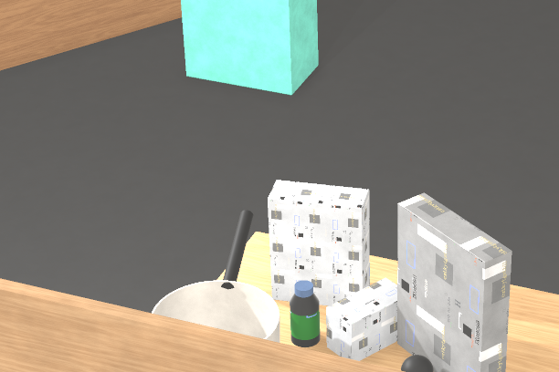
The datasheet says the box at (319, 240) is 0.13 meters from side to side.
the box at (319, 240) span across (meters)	0.13
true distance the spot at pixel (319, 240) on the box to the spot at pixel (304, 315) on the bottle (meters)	0.11
